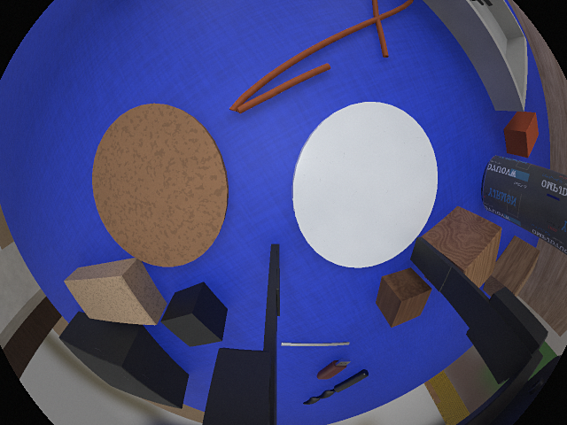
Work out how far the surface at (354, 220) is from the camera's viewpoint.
9.8cm
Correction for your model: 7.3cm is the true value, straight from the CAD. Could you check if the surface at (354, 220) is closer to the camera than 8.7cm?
yep
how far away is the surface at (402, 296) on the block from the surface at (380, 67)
9.9cm
